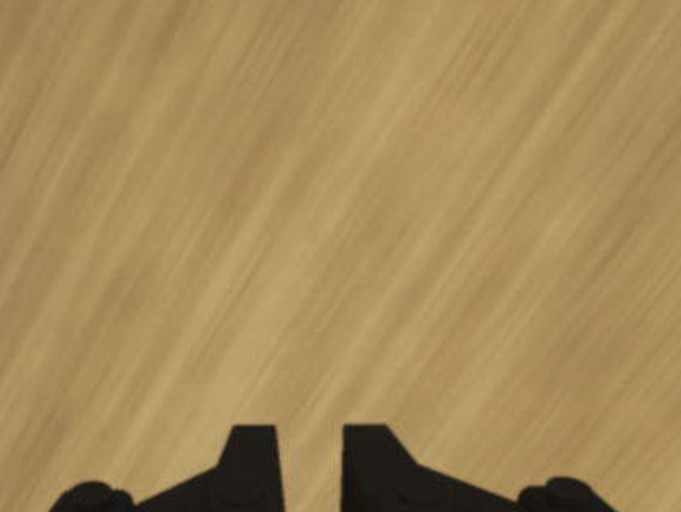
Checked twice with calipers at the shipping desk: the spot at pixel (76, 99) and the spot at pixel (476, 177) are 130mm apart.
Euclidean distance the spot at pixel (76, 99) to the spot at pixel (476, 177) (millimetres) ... 130
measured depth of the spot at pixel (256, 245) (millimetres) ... 294
